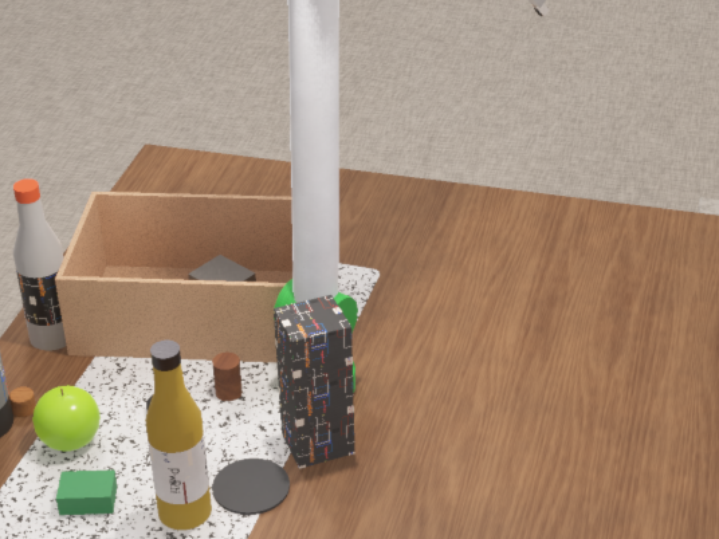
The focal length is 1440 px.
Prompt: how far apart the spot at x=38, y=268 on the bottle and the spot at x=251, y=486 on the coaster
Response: Approx. 0.39 metres.

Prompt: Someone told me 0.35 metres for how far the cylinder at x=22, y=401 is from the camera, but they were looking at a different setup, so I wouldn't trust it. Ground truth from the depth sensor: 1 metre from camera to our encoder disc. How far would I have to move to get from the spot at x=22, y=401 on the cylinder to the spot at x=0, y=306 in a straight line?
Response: Approx. 1.47 metres.

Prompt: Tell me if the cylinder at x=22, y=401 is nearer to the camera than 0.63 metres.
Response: No.

